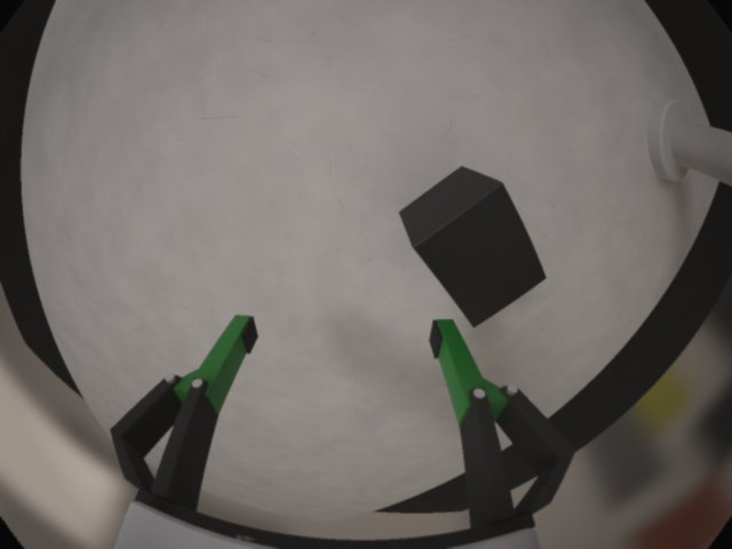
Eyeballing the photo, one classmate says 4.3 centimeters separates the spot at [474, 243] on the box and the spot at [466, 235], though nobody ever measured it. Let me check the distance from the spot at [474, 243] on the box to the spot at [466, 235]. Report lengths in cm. 0.7 centimeters
